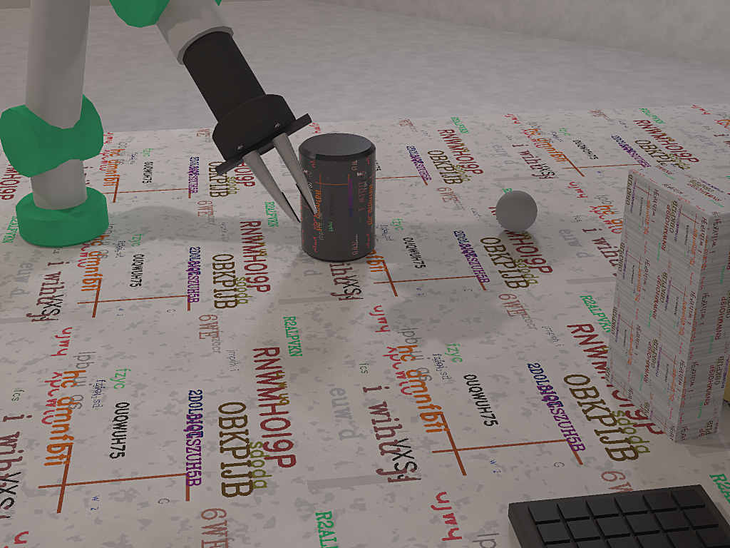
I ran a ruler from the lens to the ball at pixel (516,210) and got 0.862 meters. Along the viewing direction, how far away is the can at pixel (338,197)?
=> 0.802 meters
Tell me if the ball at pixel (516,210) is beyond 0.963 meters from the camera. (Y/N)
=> N
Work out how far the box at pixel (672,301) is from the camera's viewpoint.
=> 0.59 meters
